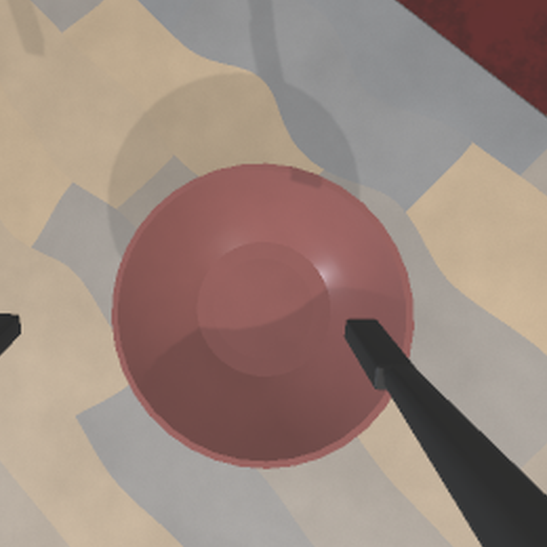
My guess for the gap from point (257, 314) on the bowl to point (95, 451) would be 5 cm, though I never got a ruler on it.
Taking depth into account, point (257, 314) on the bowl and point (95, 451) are 12 cm apart.
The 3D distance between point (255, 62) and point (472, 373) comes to 20 cm.
